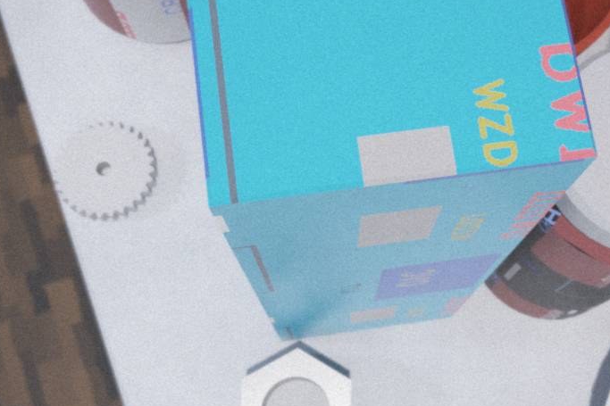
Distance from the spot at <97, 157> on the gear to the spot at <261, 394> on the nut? 11.3 centimetres
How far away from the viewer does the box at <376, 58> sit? 15.7 centimetres
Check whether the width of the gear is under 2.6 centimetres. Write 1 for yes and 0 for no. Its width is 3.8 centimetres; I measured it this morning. 0
